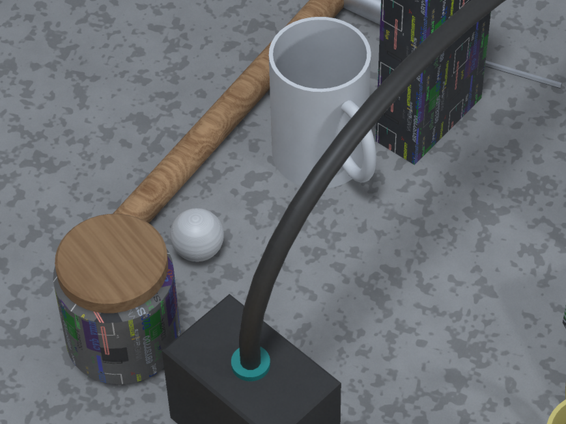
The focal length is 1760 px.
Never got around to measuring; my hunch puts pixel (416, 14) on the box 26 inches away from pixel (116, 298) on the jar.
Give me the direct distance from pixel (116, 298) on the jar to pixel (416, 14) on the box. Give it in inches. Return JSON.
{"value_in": 11.6}
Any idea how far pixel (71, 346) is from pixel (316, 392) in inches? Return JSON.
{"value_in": 7.8}
